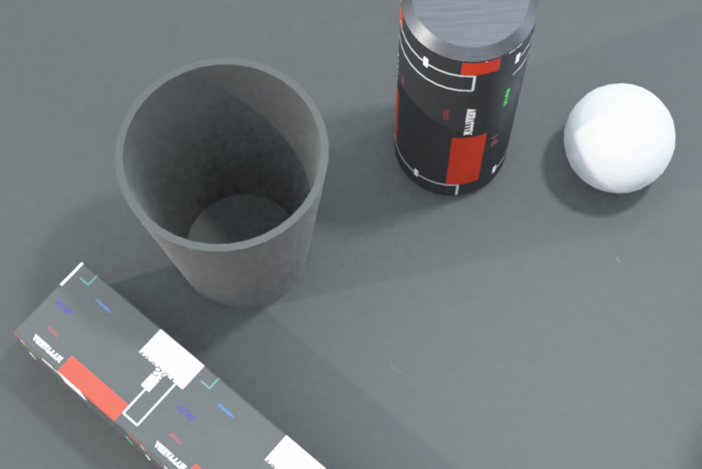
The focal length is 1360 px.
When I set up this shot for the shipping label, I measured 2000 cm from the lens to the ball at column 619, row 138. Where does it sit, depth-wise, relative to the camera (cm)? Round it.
2000 cm can't be right. It looks like about 59 cm.
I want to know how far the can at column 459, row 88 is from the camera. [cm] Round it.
53 cm
